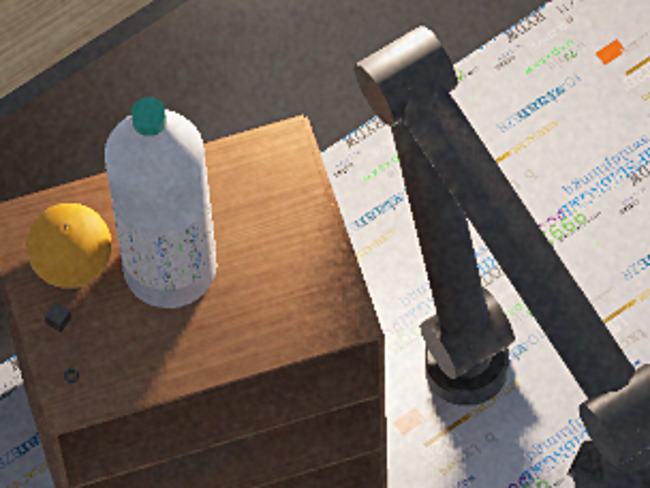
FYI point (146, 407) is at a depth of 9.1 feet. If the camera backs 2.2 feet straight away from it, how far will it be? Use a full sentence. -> That comes to 11.3 feet.
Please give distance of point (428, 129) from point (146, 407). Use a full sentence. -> Point (428, 129) and point (146, 407) are 1 foot apart.
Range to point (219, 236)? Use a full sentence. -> The camera depth at point (219, 236) is 9.3 feet.
